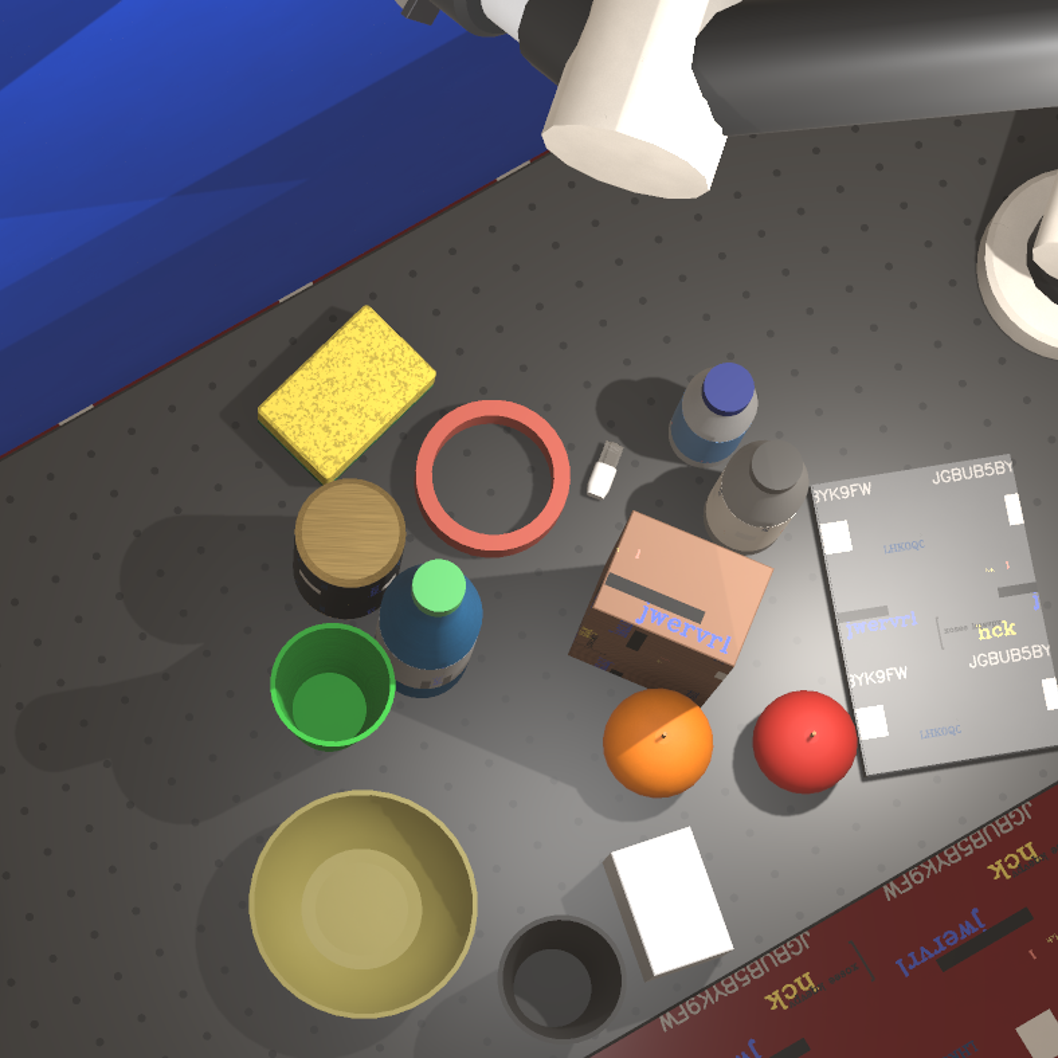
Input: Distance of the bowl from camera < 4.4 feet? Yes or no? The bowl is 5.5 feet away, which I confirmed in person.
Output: no
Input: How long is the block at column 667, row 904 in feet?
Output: 0.2 feet
